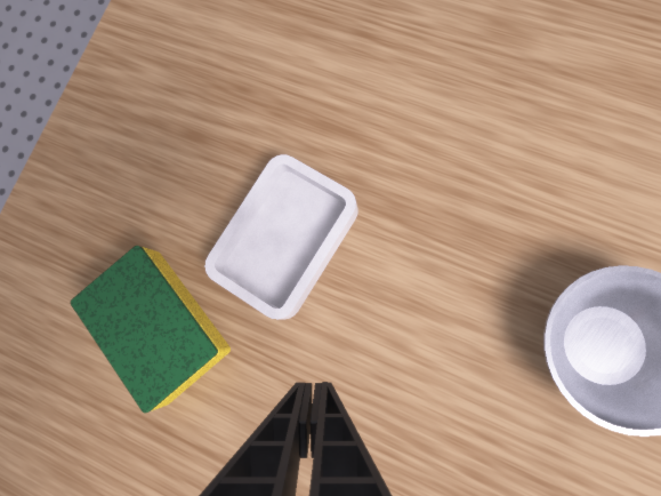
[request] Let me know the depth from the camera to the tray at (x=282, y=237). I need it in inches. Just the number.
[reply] 13
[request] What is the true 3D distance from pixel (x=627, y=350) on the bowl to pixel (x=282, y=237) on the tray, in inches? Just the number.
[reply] 9.5
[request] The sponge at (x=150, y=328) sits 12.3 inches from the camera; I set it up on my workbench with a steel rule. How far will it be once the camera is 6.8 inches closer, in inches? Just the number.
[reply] 5.5
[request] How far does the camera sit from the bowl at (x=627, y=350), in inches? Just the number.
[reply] 11.7
